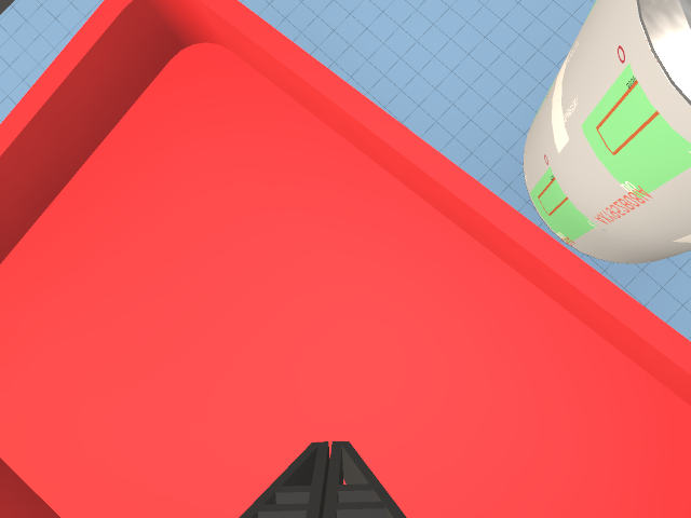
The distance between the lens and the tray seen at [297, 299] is 0.22 metres.
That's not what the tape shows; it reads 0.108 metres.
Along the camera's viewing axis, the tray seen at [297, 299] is 0.108 metres out.
